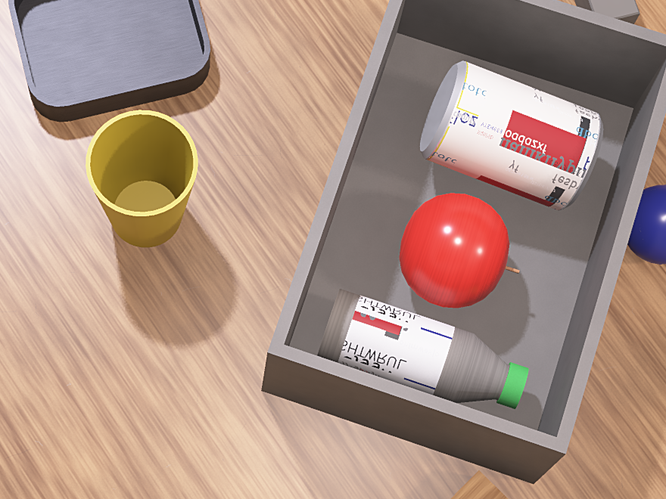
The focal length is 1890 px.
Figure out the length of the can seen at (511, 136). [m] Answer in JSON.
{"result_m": 0.12}
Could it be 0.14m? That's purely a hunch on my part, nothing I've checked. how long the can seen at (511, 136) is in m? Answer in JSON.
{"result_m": 0.12}
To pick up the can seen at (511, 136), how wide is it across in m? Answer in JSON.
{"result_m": 0.07}
